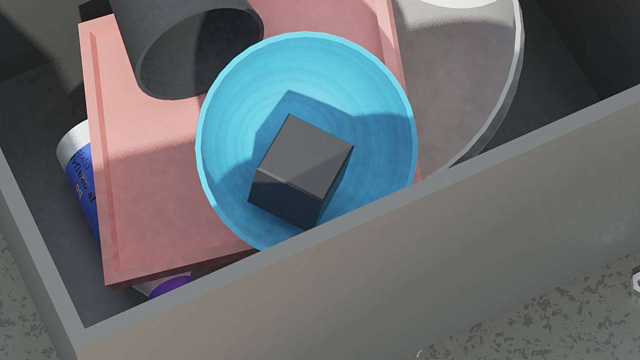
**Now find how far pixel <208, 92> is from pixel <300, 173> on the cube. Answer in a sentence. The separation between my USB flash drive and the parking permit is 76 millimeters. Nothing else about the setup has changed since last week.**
My estimate is 67 millimeters.

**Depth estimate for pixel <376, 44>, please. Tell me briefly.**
Close to 1102 millimeters.

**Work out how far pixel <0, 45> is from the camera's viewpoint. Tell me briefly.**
1197 millimeters, roughly.

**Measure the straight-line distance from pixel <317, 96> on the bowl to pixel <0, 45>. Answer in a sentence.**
The distance is about 242 millimeters.

